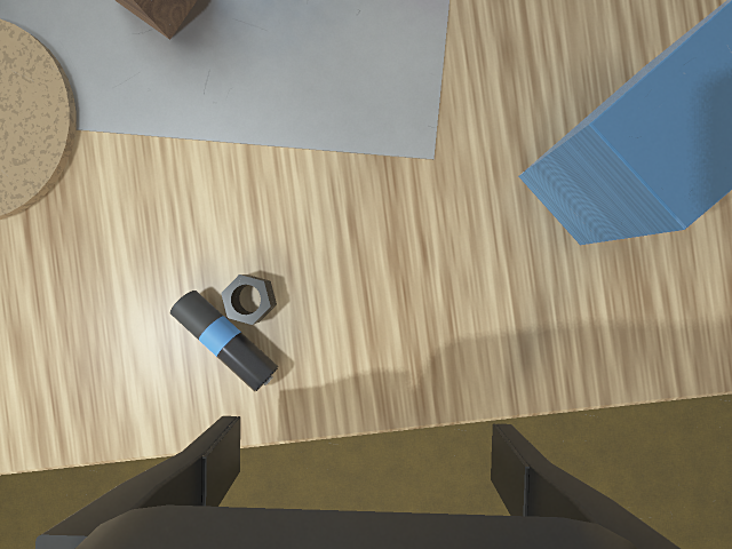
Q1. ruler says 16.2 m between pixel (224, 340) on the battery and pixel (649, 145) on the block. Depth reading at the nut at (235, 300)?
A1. Roughly 17.5cm.

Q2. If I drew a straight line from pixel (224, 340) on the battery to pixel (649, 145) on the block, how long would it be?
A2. I think there's been a mix-up: it looks like 16.2cm, not 16.2 m.

